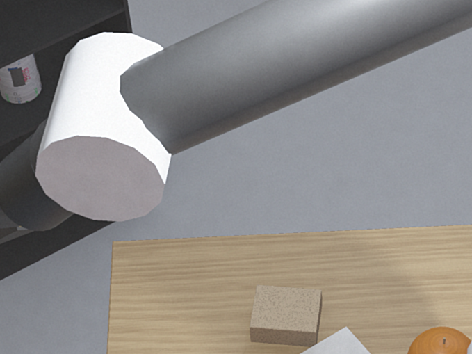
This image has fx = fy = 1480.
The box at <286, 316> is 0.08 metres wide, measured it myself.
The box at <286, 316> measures 0.08 metres across.
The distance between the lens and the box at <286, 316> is 1.73 metres.
